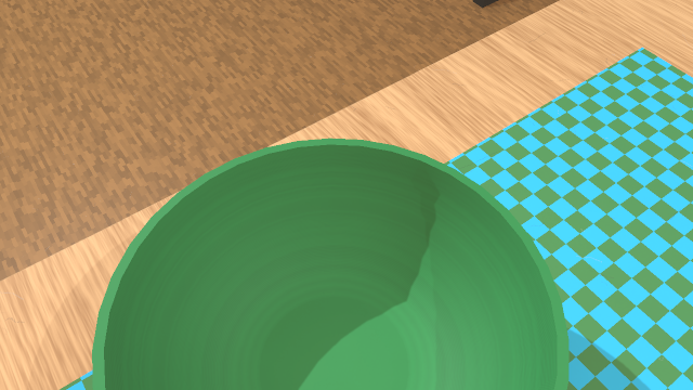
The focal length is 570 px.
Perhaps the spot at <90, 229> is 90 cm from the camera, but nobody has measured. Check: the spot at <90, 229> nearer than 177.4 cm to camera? yep
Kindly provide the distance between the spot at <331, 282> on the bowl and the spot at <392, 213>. ~3.4 cm
